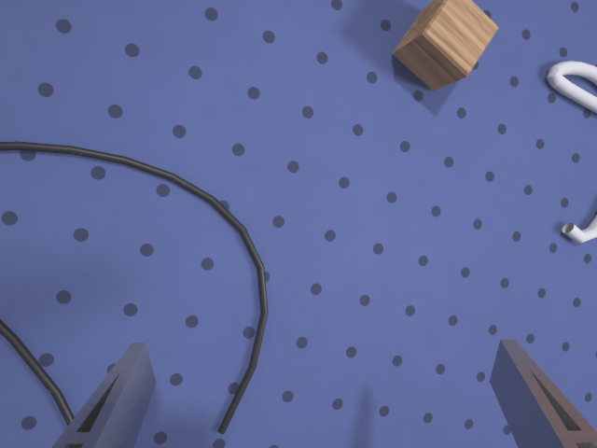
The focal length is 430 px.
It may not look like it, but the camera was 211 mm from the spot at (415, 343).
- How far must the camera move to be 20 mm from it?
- 191 mm.
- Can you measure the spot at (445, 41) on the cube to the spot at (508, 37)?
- 63 mm.
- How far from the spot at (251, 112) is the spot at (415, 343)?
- 133 mm.
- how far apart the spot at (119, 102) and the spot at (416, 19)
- 136 mm.
